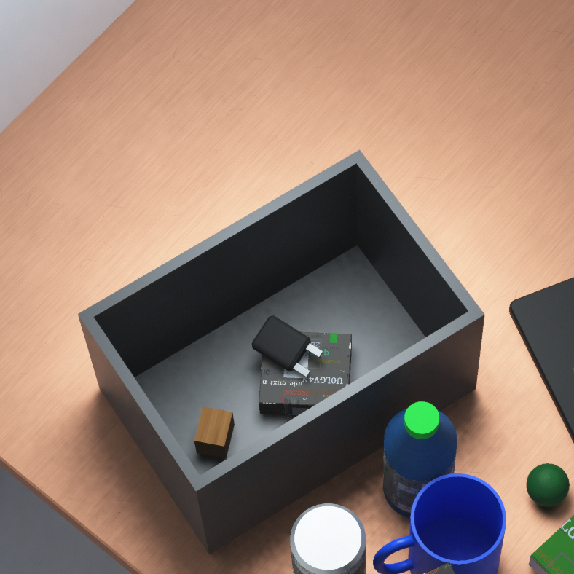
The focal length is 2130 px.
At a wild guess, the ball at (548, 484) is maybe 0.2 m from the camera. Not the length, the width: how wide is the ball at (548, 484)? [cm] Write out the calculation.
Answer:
Distance from the camera ≈ 195.6 cm
Edges: (530, 496), (565, 473)
Apparent span = sqrt((565 - 530)^2 + (496 - 473)^2) = 42 px
Physical span = distance from the camera * apparent span / focal length = 195.6 * 42 / 2130 = 3.9 cm
